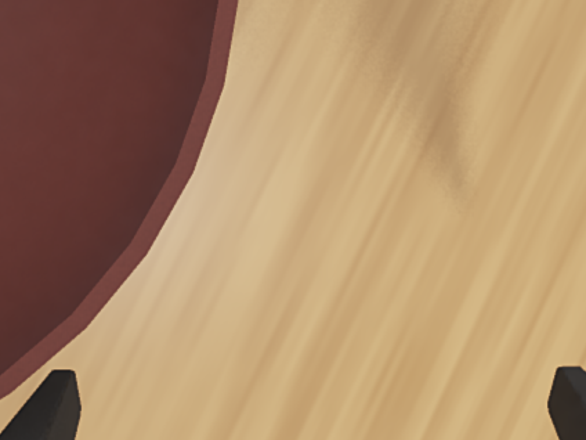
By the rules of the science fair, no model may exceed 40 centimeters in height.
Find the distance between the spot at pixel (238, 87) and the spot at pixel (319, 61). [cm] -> It's about 1.9 centimeters.
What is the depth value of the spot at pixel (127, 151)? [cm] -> 13 centimeters.
